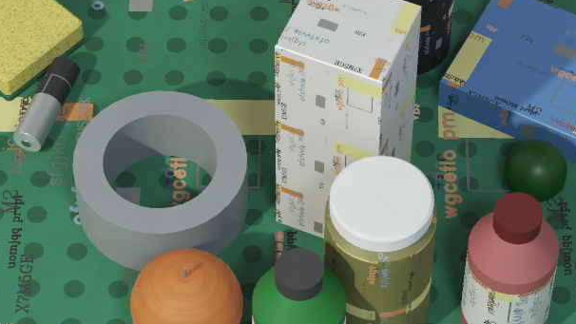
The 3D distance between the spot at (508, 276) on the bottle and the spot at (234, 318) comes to 0.2m.
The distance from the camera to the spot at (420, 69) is 1.6m.
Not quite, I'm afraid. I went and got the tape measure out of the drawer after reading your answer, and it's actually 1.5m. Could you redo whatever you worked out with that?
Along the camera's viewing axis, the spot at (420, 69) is 1.5m out.
